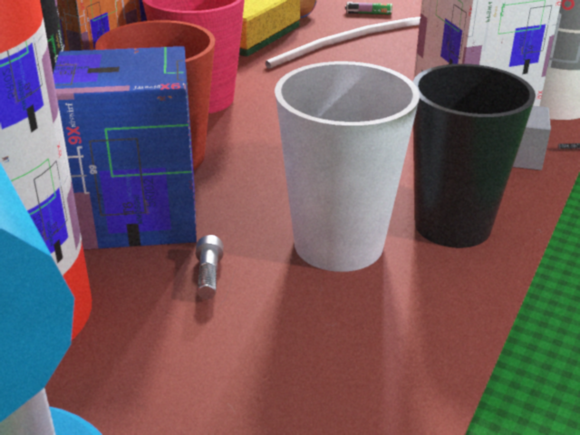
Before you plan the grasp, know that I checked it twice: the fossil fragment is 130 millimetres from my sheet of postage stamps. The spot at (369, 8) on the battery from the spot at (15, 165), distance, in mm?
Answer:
The straight-line distance between the spot at (369, 8) on the battery and the spot at (15, 165) is 507 millimetres.
